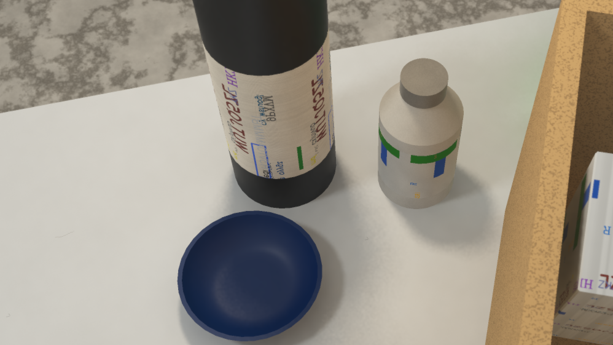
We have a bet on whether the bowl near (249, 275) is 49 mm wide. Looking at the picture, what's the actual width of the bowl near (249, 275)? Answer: 95 mm.
